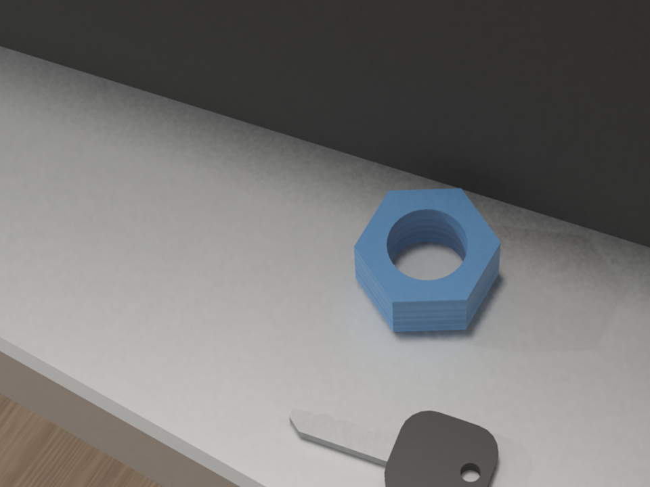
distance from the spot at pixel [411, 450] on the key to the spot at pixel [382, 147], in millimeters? 68 mm.
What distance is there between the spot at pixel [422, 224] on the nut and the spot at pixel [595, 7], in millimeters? 78 mm.
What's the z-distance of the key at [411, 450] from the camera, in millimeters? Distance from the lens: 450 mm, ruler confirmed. 450 mm.
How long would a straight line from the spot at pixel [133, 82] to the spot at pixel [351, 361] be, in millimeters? 82 mm.
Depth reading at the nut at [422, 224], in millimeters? 470 mm.
